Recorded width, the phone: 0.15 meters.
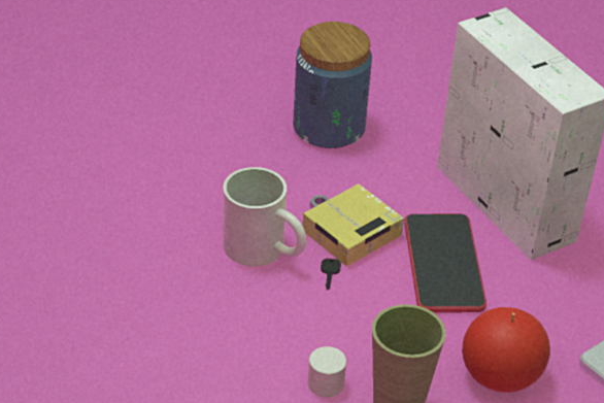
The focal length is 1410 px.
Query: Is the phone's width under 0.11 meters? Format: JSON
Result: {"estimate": false}
